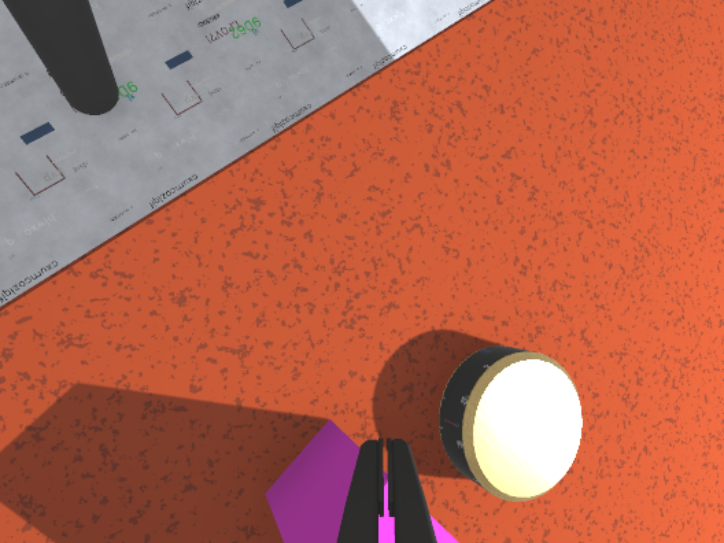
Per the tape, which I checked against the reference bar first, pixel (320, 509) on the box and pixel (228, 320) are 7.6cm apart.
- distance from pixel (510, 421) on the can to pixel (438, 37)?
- 17.8cm
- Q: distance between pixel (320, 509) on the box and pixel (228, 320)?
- 7.6cm
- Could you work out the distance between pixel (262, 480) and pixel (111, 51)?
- 69.9cm
